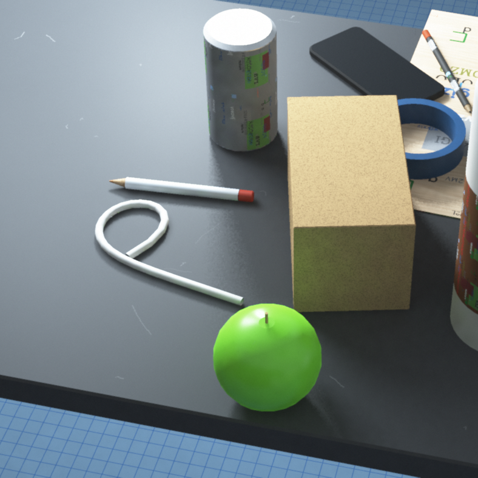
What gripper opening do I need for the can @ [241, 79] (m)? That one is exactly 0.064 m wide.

0.064 m

